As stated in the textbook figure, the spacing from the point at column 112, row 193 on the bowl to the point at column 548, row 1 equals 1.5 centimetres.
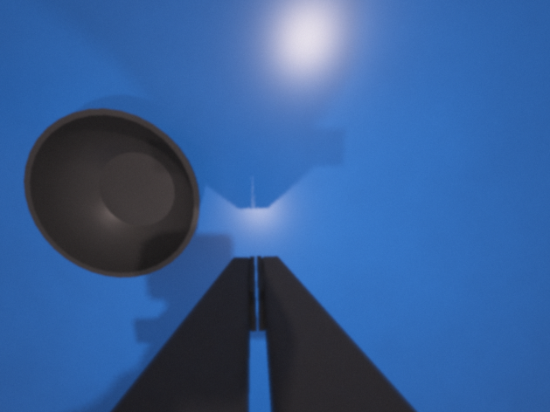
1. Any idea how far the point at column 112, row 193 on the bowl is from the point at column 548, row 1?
That 1.5 centimetres doesn't fit this picture. I'd estimate 27.5 centimetres.
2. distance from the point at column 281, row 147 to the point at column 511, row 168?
Somewhere around 14.9 centimetres.
